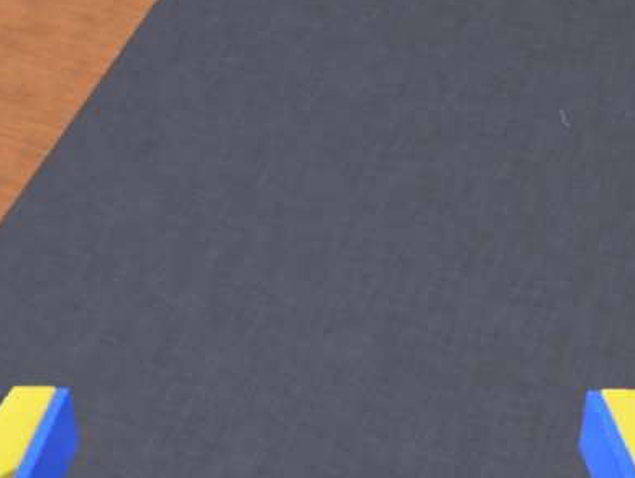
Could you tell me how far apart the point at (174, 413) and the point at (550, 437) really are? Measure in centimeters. 15.3 cm
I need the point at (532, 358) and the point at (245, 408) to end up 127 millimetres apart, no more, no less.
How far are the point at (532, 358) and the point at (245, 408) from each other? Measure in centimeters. 11.9 cm
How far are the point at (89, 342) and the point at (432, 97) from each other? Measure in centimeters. 19.9 cm
